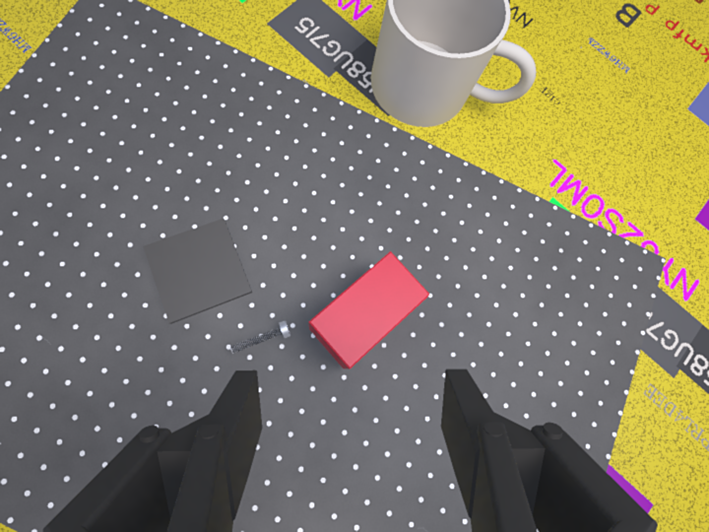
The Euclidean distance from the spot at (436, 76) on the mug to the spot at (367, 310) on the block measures 16.7 cm.
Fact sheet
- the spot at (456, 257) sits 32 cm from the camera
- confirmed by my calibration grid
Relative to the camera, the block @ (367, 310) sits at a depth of 25.1 cm.
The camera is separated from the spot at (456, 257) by 32 cm.
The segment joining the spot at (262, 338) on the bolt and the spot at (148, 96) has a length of 21.1 cm.
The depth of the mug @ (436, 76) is 28.5 cm.
